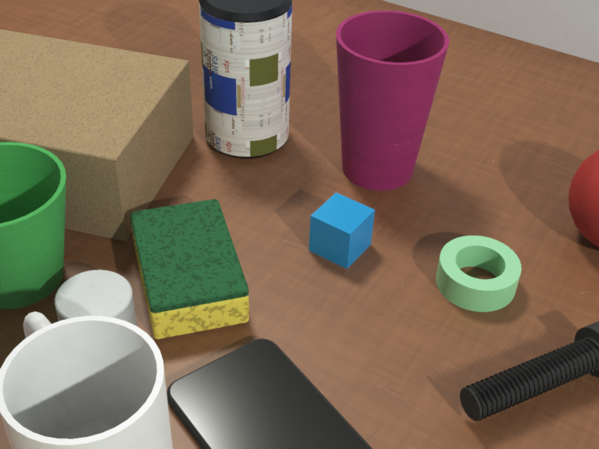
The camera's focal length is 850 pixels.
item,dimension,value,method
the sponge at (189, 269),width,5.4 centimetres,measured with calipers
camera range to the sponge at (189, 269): 46.6 centimetres.
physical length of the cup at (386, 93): 11.5 centimetres.
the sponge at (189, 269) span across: 5.4 centimetres.
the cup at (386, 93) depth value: 51 centimetres.
